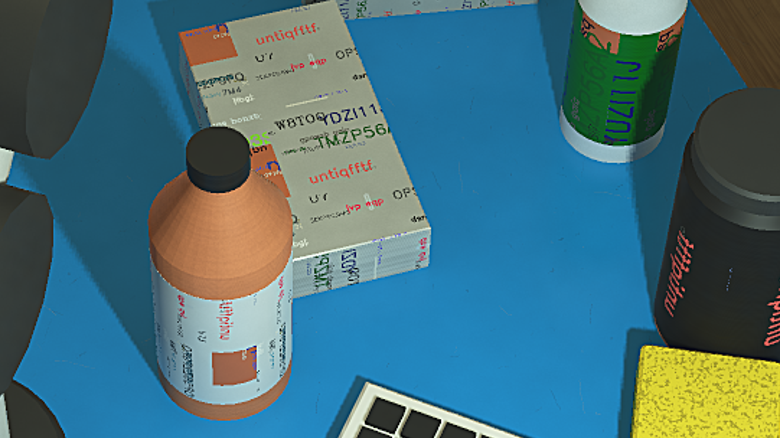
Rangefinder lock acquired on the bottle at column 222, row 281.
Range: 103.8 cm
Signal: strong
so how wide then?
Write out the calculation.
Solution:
Distance ~ 103.8 cm, as given
Opposite edges: (152, 273), (291, 273)
Apparent size = 291 - 152 = 139 px
Focal length ~ 2480 px
True size = distance * apparent size / focal length = 103.8 * 139 / 2480 = 5.8 cm
